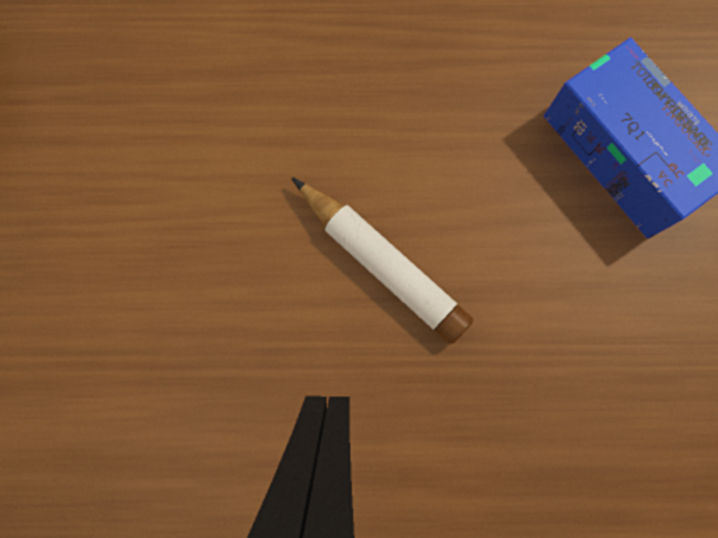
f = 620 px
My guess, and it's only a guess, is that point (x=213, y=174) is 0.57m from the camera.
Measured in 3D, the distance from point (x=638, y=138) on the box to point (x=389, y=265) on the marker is 0.11m.
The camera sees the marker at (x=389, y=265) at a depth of 0.26m.
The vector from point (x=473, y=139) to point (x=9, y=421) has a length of 0.24m.
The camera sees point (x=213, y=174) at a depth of 0.29m.
